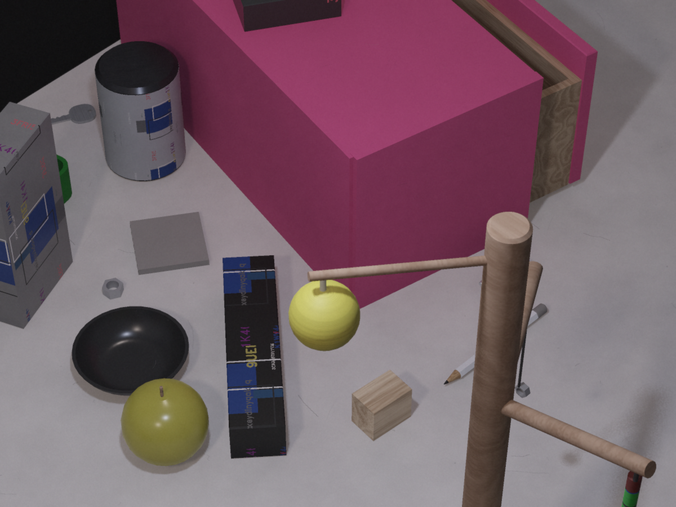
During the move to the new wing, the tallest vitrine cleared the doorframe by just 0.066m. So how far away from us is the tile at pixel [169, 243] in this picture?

Approximately 1.49m.

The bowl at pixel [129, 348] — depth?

It's about 1.4m away.

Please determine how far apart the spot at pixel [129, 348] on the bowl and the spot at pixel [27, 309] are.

Somewhere around 0.09m.

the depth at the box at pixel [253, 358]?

Approximately 1.35m.

